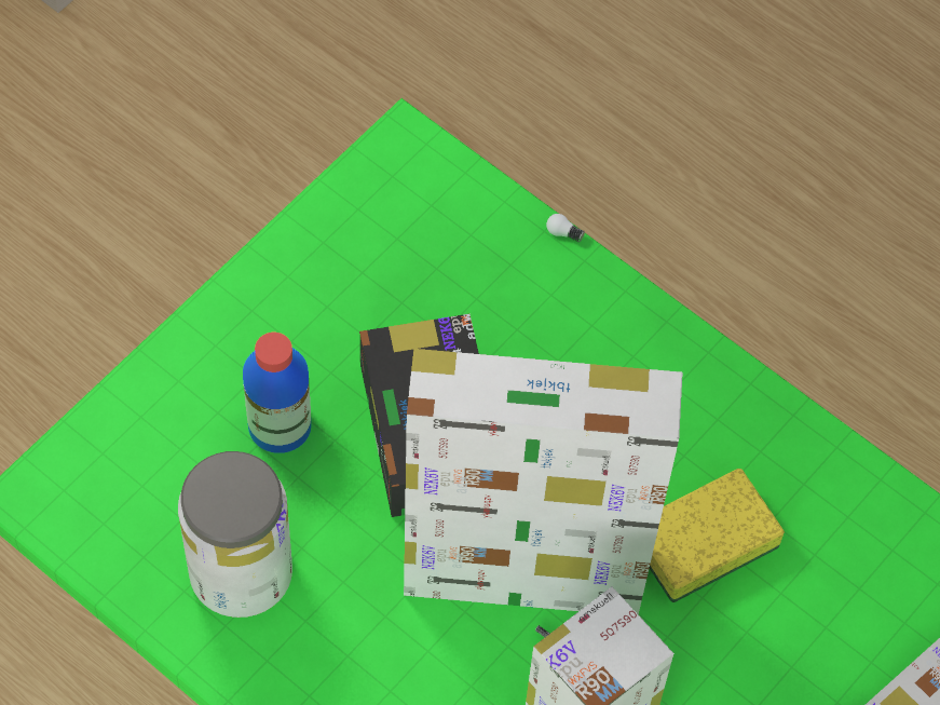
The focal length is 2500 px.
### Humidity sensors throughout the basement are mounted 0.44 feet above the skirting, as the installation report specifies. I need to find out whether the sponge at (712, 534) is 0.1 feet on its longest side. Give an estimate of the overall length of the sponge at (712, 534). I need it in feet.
0.4 feet.

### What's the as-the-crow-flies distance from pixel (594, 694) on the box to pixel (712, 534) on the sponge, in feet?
1 foot.

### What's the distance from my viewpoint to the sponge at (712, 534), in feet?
6.8 feet.

